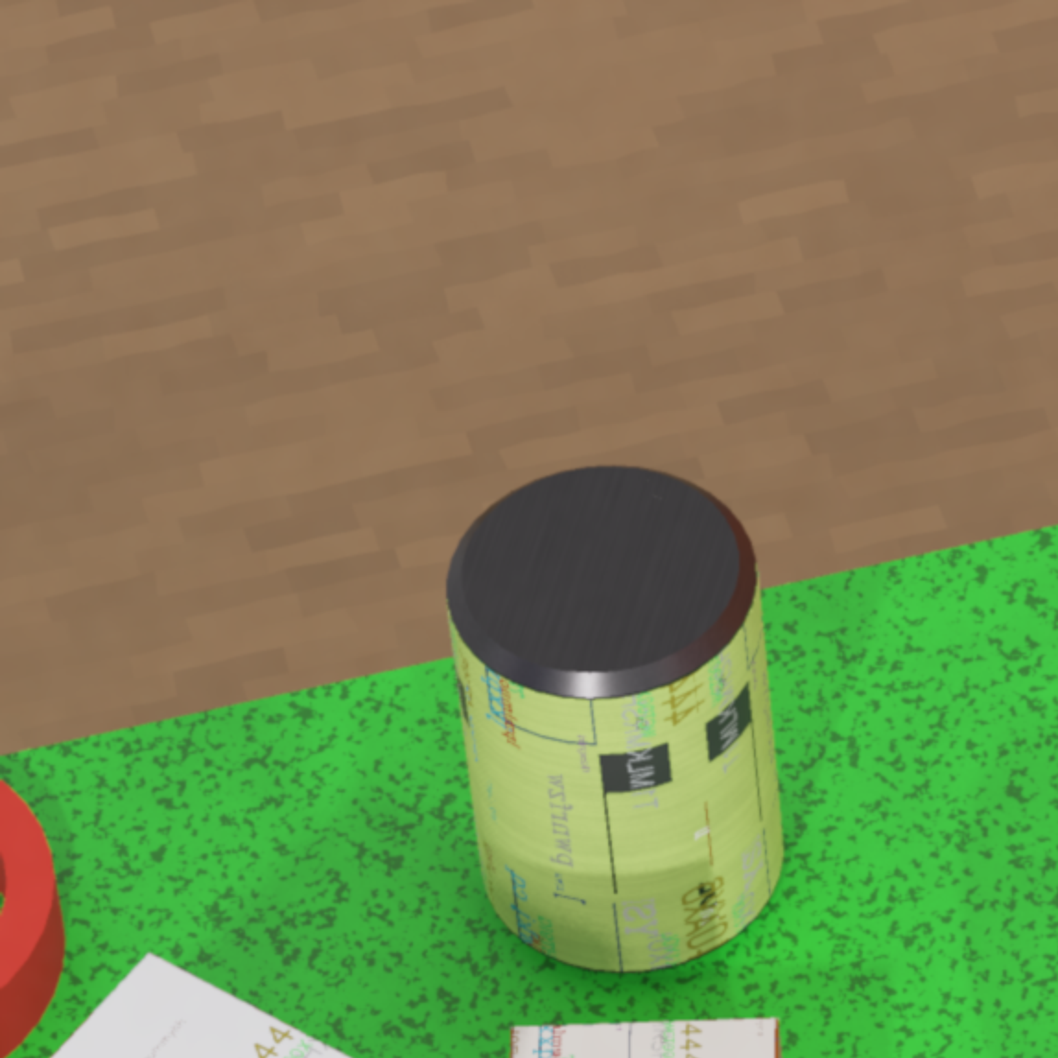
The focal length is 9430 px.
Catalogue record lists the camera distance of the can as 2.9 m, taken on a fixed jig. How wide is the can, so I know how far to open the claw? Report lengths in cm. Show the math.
Depth ≈ 290.0 cm, as given
Edges: (465, 736), (769, 702)
Span in the image = √((769 − 465)² + (736 − 702)²) = 306 px
True span = depth × span in the image / focal length = 290.0 × 306 / 9430 = 9.4 cm
